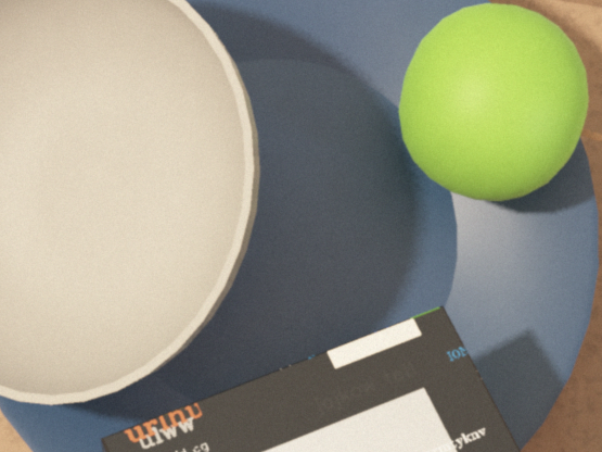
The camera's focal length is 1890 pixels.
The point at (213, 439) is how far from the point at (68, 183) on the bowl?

11.8 cm.

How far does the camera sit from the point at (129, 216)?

65.3 cm.

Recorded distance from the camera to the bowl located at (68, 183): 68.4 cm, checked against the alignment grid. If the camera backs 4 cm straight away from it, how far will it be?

72.4 cm.

